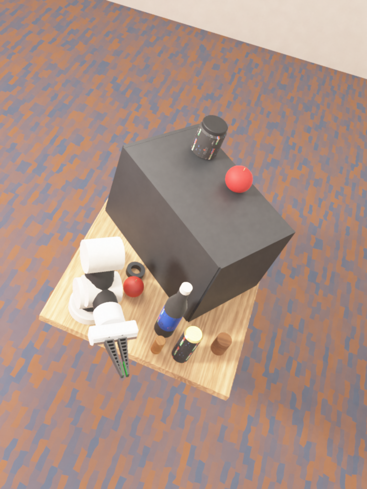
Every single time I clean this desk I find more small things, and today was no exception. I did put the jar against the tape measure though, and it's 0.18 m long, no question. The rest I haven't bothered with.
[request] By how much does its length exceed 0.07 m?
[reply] 0.11 m
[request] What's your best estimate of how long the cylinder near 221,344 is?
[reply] 0.1 m
